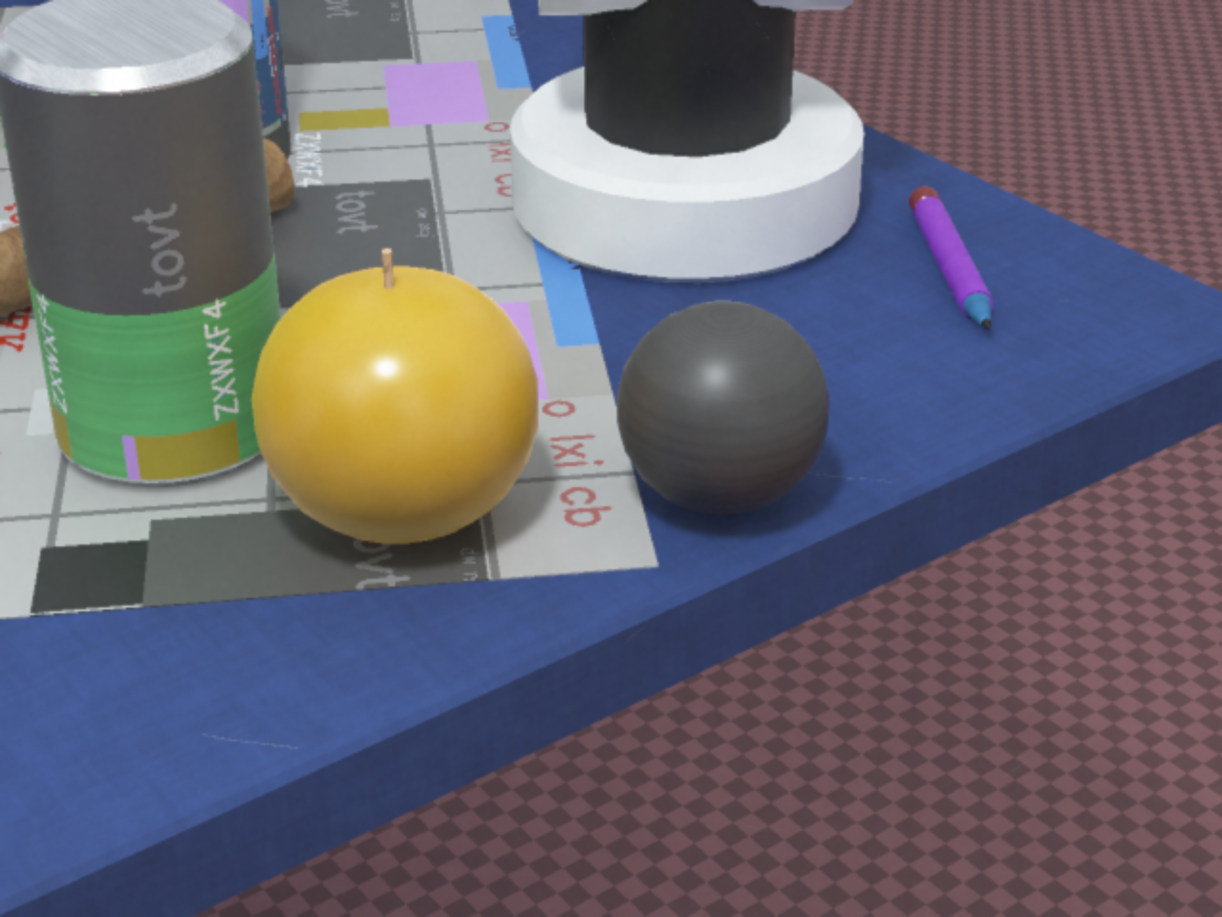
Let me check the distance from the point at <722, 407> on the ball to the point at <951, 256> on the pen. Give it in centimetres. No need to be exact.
18 centimeters
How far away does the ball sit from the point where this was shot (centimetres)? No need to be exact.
52 centimeters
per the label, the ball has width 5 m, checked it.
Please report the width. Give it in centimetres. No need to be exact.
It looks closer to 5 centimeters, so I'd double-check that 5 m.
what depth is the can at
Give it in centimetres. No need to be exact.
52 centimeters
